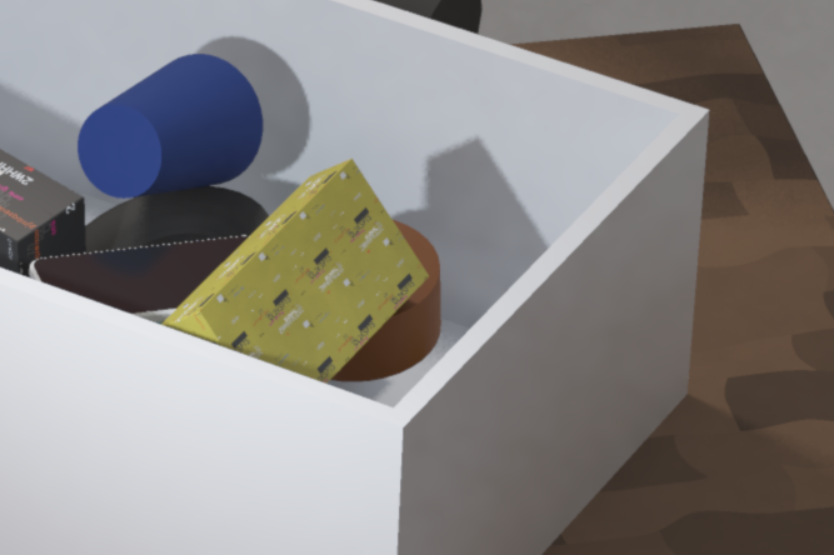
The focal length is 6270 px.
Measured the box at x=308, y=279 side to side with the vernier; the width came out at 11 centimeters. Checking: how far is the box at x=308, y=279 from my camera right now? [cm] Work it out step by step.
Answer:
True span ~ 11.0 cm (your figure)
Opposite edges: (250, 235), (361, 346)
Span in the image = sqrt((361 - 250)**2 + (346 - 235)**2) = 157 px
Distance from the camera = focal length * true span / span in the image = 6270 * 11.0 / 157 = 439.3 cm
